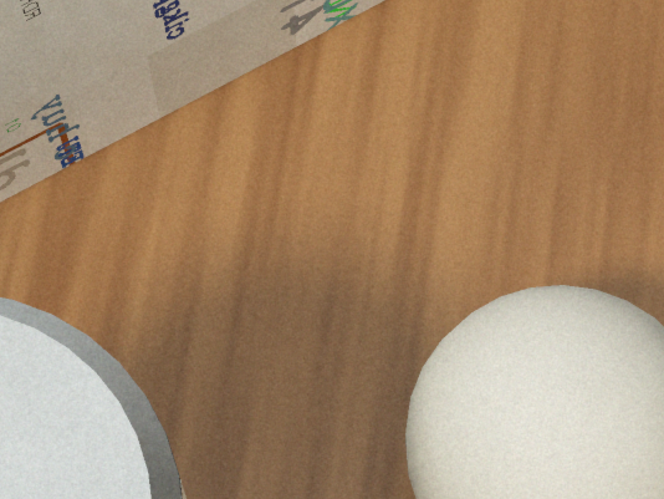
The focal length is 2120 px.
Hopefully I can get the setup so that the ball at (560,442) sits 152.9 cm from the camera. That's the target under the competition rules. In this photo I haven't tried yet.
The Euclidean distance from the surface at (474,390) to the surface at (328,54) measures 10.8 cm.
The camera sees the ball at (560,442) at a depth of 36.1 cm.
